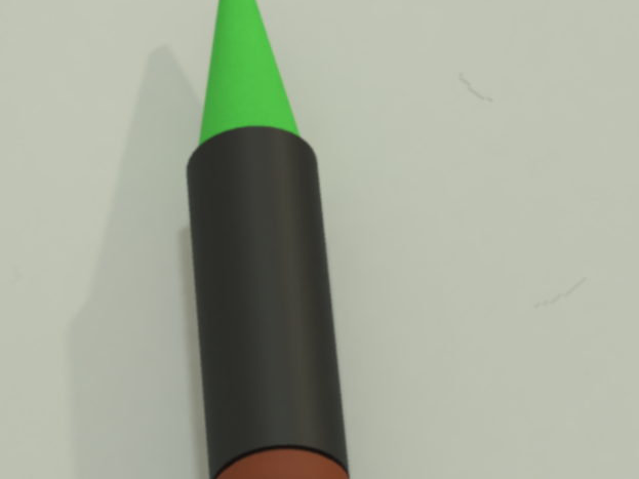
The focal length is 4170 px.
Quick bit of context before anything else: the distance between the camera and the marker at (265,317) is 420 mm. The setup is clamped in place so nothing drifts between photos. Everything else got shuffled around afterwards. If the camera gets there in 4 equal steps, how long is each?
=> 105 mm
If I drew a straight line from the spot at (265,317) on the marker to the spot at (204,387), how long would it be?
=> 9 mm
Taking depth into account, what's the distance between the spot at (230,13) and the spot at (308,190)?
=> 28 mm
